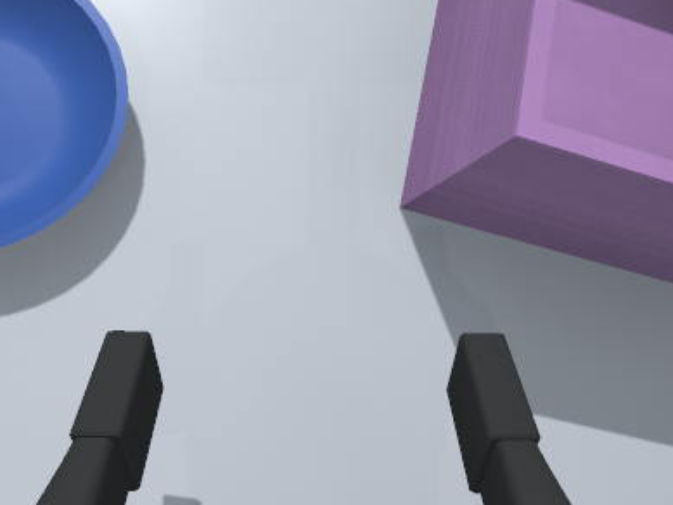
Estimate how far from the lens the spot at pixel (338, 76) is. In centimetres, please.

about 18.2 cm

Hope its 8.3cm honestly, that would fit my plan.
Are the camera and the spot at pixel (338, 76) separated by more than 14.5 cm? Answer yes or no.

yes

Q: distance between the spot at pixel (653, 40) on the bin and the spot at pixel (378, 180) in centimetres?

about 12.2 cm

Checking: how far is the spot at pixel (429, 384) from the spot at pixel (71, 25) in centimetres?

about 14.7 cm

